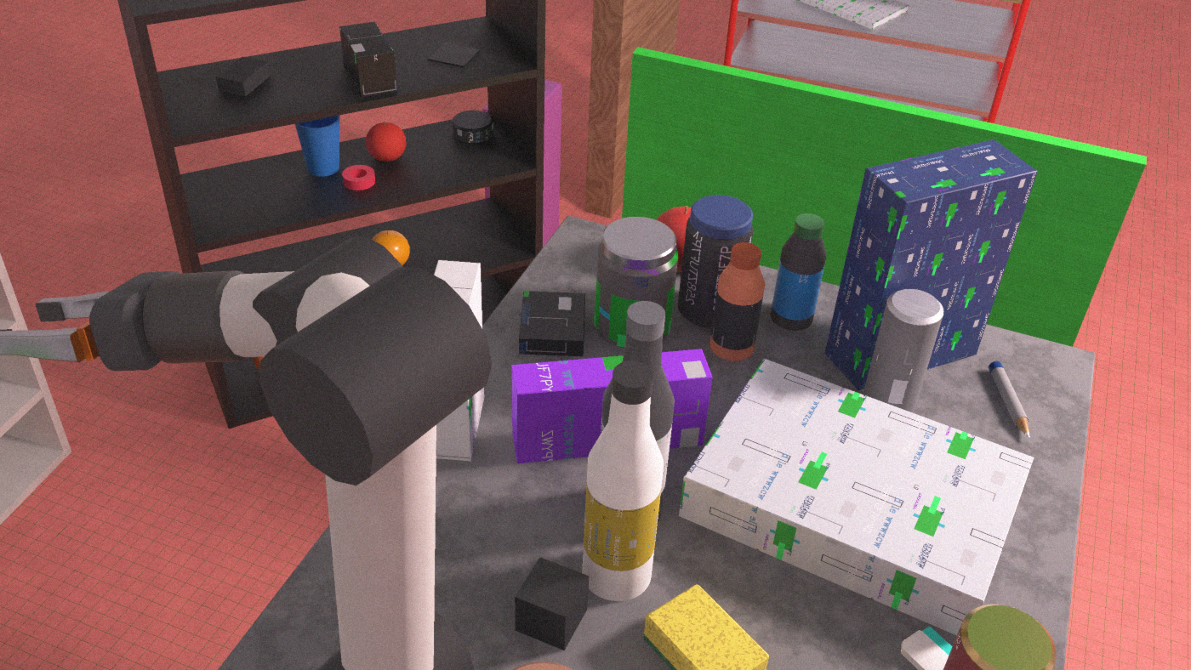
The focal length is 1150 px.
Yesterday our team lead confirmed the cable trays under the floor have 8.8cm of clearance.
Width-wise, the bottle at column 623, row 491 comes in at 6cm.
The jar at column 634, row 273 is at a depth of 115cm.
